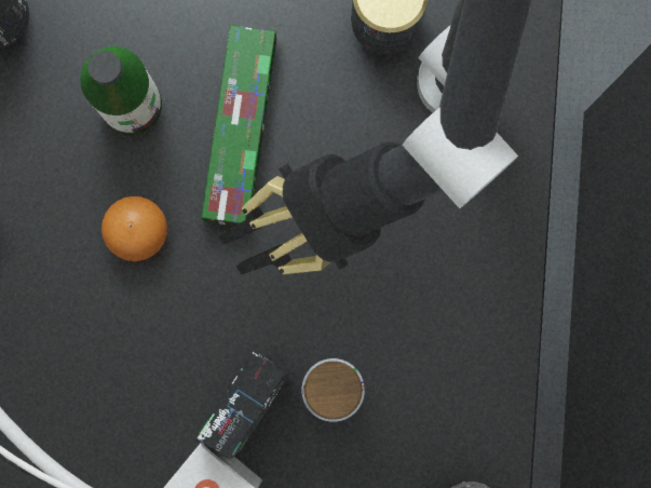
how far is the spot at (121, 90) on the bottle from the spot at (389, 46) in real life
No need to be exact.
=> They're about 29 cm apart.
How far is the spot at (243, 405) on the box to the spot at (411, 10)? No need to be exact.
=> It's about 42 cm.
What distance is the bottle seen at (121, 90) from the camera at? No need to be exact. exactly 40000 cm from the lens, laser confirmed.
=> I think there's been a mix-up: it looks like 143 cm, not 40000 cm.
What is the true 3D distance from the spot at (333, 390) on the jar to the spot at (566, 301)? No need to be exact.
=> Around 110 cm.
